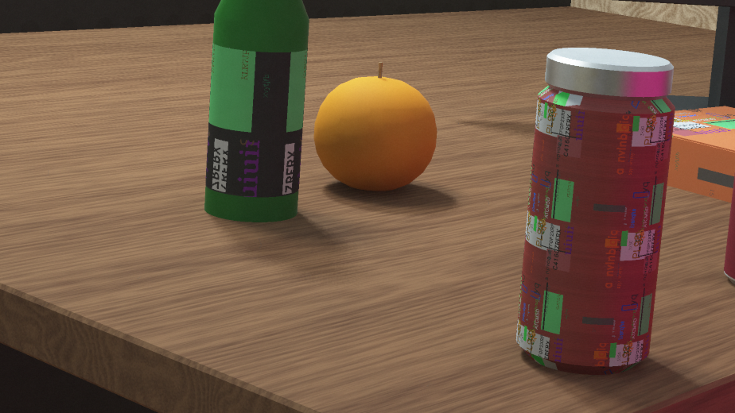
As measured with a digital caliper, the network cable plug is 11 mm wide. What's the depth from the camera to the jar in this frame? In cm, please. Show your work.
Real size ≈ 6.0 cm
Edge pixels: (528, 205), (663, 218)
Apparent size = √((663 - 528)² + (218 - 205)²) = 136 px
Focal length ≈ 1640 px
Depth = focal length × real size / apparent size = 1640 × 6.0 / 136 = 72.4 cm
